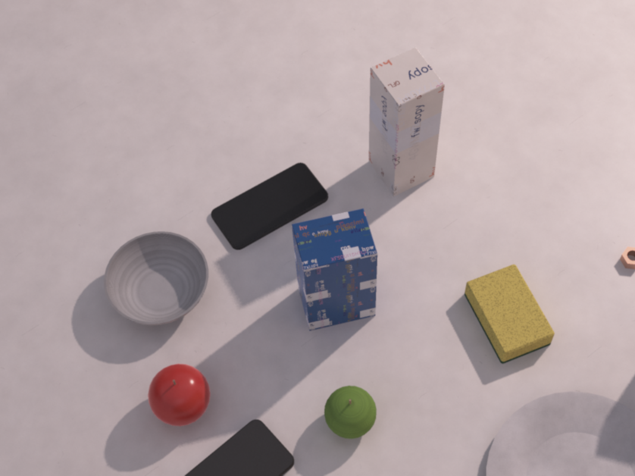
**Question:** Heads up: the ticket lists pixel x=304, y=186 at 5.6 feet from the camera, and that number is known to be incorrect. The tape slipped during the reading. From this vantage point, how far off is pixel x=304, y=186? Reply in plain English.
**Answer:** The scene depth at pixel x=304, y=186 is 4.8 feet.

